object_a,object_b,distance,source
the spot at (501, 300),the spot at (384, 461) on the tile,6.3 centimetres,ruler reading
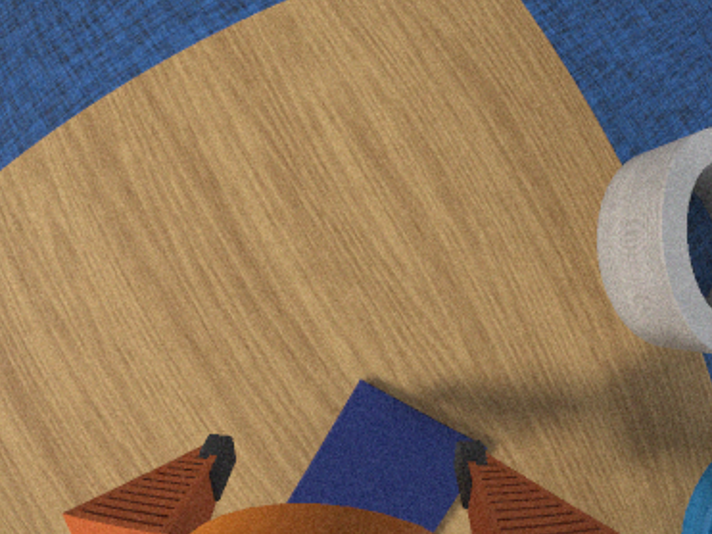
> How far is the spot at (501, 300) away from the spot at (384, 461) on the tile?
6.3 centimetres
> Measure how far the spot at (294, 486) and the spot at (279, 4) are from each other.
About 15.8 centimetres
